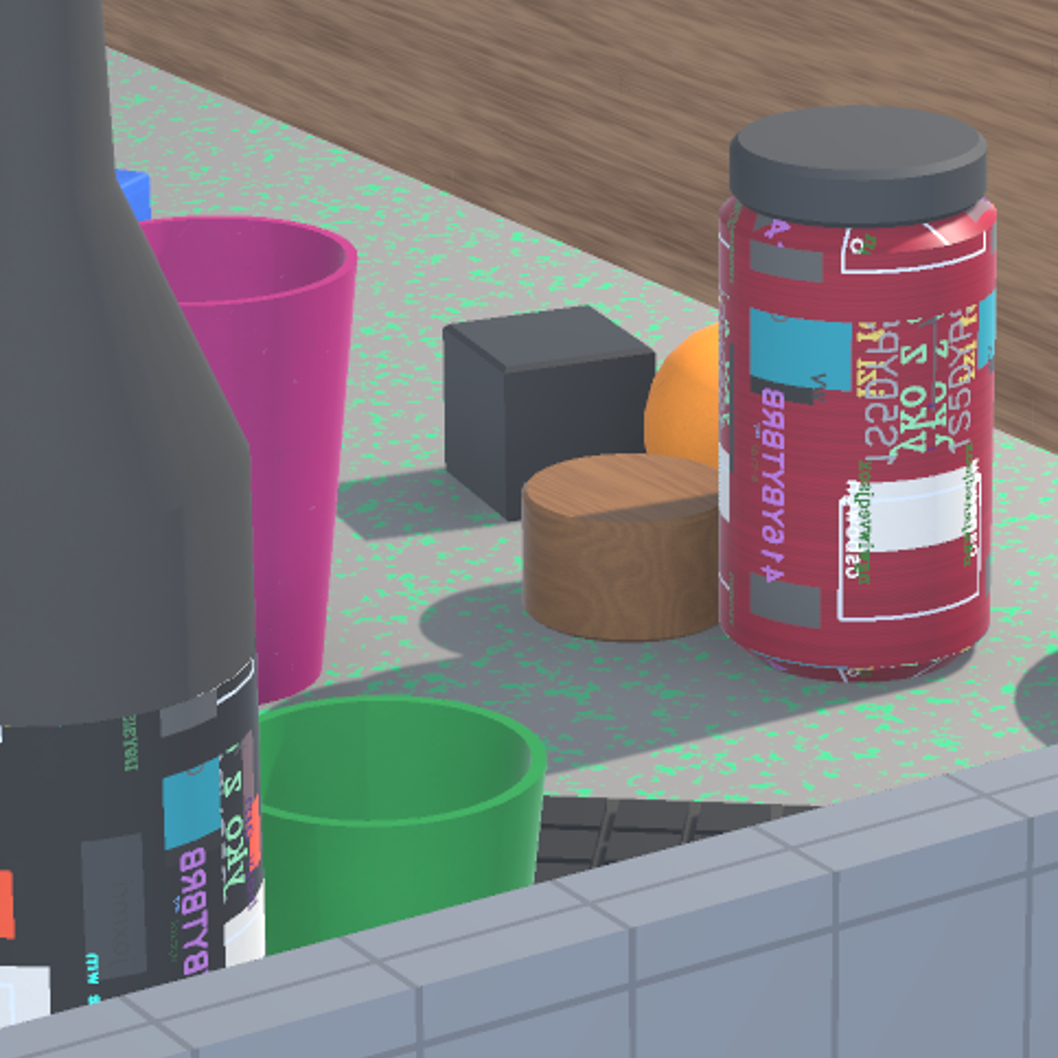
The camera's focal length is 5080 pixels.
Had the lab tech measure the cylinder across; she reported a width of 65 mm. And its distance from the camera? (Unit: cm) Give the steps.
Physical span ≈ 6.5 cm (from the question)
Edges: (522, 547), (717, 547)
Span in pixels = 717 − 522 = 195 px
Depth = focal length × physical span ÷ span in pixels = 5080 × 6.5 ÷ 195 = 169.3 cm
